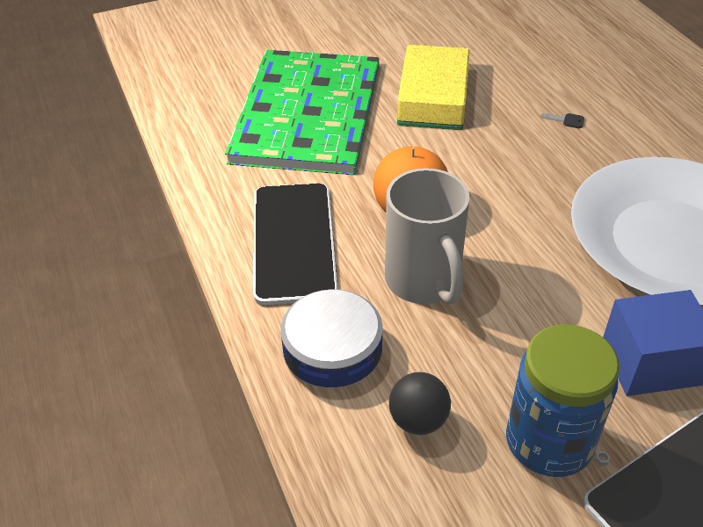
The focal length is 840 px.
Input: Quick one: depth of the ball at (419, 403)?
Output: Depth: 63.4 centimetres.
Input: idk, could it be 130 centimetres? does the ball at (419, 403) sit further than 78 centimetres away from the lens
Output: nope
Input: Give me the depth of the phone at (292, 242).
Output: The camera is 80.5 centimetres from the phone at (292, 242).
